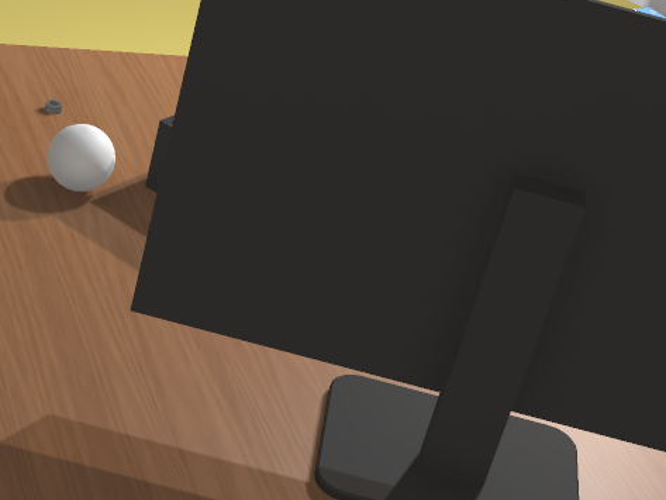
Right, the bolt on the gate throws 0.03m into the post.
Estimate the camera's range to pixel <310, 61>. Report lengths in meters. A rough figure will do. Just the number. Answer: 1.3
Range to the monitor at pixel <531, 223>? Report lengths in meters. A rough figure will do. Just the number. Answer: 1.3
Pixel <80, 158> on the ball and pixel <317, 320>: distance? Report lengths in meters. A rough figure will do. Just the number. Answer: 0.4
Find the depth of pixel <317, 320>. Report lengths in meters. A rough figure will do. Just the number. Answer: 1.4
